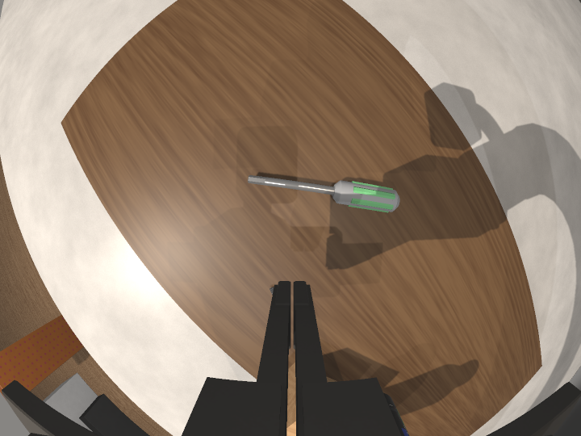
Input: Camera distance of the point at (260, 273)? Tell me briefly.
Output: 153 mm or so.
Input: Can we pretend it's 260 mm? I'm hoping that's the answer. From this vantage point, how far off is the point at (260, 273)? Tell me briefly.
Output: It's about 153 mm away.
